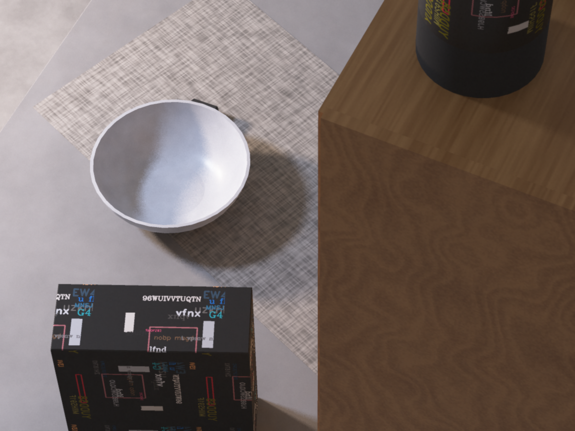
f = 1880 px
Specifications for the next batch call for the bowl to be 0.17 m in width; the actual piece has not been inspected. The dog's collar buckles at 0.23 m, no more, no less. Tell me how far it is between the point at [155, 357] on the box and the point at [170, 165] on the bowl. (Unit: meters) Just about 0.36 m.
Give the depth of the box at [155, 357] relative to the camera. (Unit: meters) 1.5 m.
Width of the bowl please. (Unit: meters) Roughly 0.15 m.
